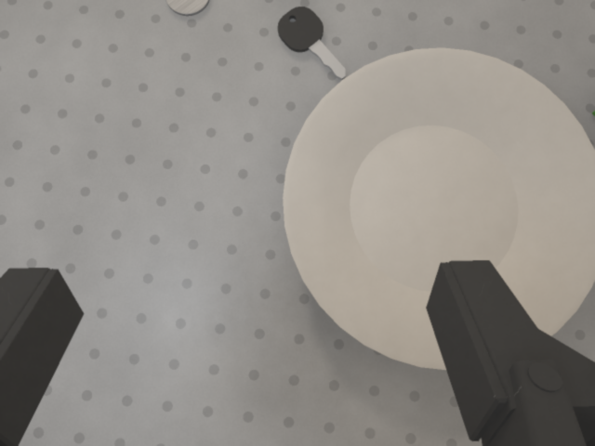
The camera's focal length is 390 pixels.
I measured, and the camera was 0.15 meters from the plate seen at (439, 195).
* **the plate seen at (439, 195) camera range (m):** 0.15
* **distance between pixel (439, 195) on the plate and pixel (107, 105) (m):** 0.136
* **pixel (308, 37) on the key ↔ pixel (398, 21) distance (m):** 0.038
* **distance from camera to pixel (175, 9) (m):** 0.16
